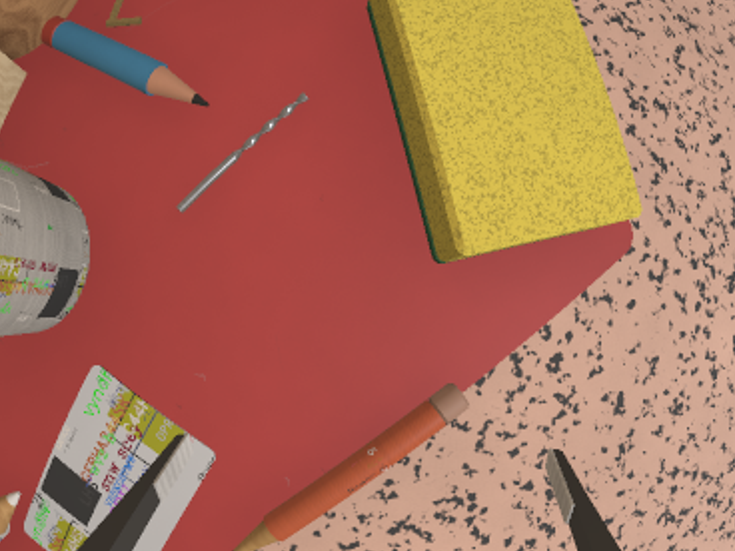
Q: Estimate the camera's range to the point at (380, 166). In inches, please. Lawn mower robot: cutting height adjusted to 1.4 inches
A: ~6 inches.
